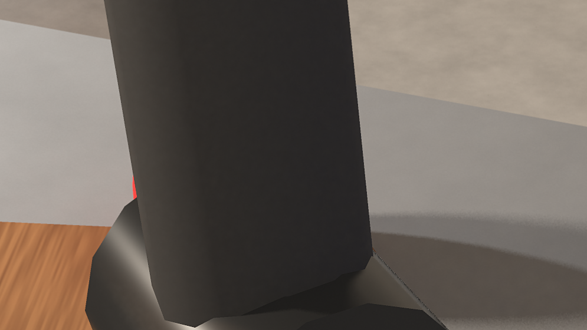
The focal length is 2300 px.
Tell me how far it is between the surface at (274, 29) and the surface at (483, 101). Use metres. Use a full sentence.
The vector from the surface at (274, 29) to the surface at (483, 101) has a length of 1.769 m.

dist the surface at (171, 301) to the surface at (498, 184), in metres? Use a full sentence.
The surface at (171, 301) and the surface at (498, 184) are 0.377 m apart.

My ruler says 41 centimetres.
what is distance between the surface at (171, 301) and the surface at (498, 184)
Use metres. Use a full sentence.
The 3D distance between the surface at (171, 301) and the surface at (498, 184) comes to 0.41 m.

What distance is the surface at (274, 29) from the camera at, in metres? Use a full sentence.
The distance from the camera to the surface at (274, 29) is 0.619 m.

